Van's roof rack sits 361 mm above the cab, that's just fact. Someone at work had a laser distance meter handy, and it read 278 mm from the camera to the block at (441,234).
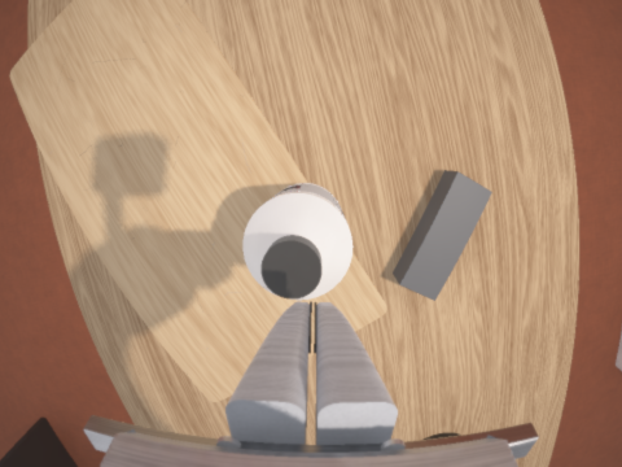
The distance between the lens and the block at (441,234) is 278 mm.
